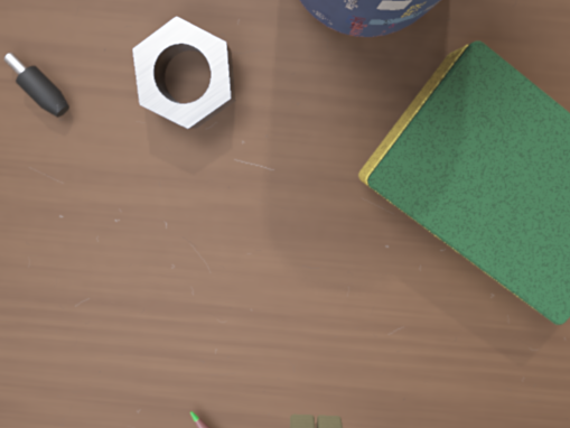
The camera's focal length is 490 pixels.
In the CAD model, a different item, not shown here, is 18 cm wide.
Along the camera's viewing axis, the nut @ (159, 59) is 20.9 cm out.
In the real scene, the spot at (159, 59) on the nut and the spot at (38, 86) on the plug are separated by 5.6 cm, point to point.
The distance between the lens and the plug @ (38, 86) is 21.5 cm.
